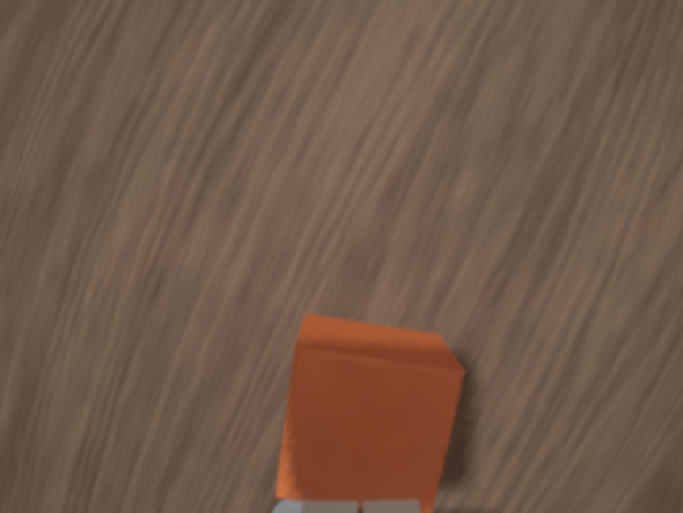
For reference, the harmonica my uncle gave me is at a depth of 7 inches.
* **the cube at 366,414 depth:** 5 inches
